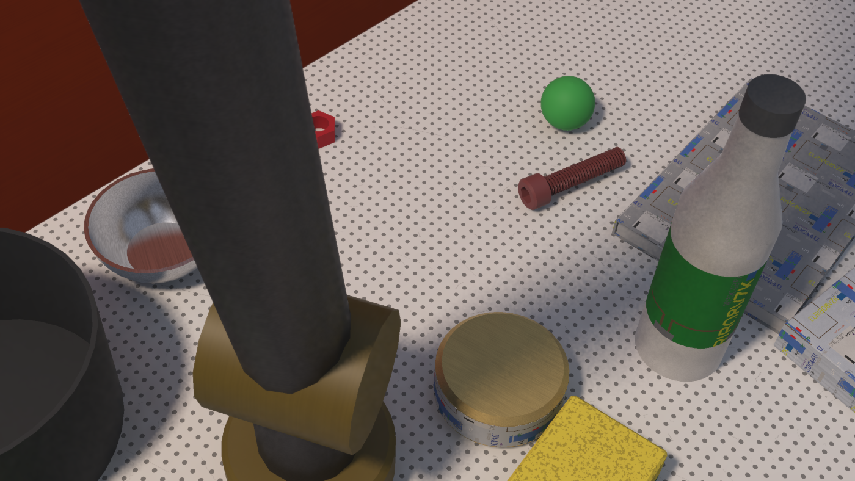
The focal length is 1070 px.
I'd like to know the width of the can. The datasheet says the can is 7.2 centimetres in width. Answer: 7.2 centimetres
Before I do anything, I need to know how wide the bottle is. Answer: 5 centimetres
